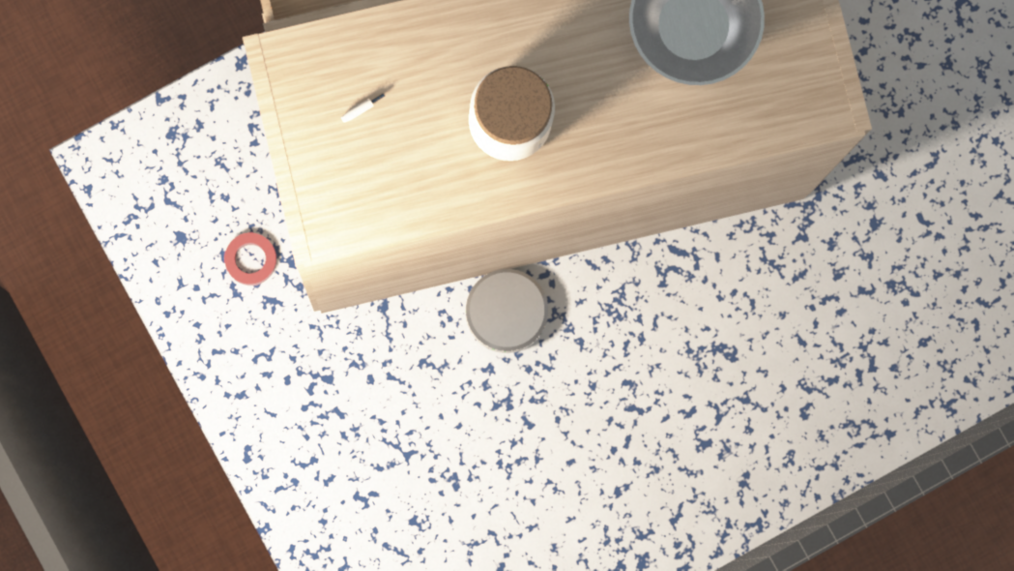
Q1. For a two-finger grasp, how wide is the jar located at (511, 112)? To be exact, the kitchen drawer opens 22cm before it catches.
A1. Looks like 7cm.

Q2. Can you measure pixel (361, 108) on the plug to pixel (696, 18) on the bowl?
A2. I get 31cm.

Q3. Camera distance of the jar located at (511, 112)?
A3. 275cm, roughly.

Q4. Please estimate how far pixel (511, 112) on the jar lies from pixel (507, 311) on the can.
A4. I get 54cm.

